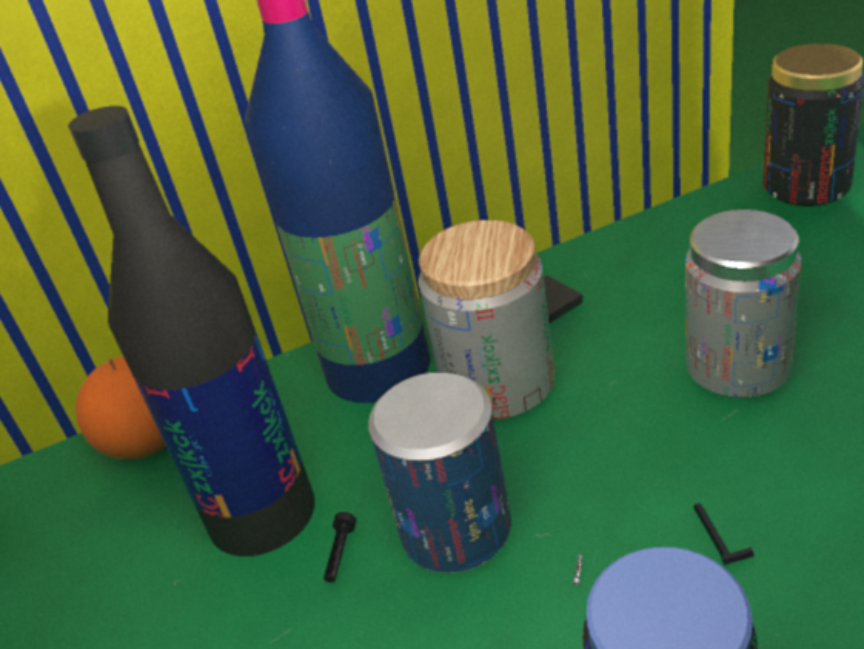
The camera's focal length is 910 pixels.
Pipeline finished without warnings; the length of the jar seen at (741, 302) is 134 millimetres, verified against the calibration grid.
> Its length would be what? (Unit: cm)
13.4 cm.
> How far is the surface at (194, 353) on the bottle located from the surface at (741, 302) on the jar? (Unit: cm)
Roughly 35.1 cm.
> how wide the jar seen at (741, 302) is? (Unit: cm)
Roughly 7.4 cm.
